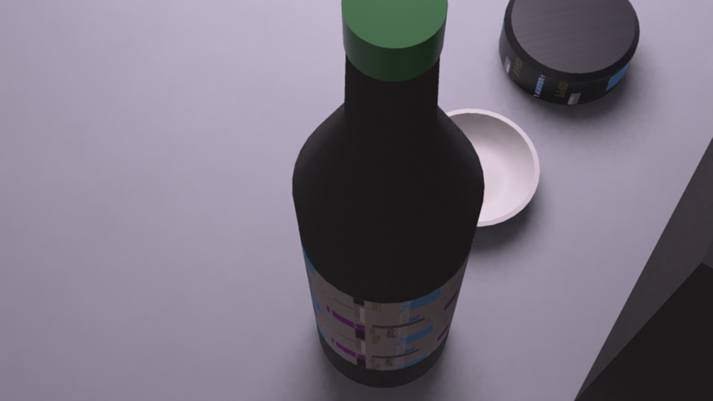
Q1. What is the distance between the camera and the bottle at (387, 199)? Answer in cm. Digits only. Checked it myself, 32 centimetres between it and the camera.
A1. 32

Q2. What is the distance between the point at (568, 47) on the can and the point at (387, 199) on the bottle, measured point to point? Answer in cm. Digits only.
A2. 28.8

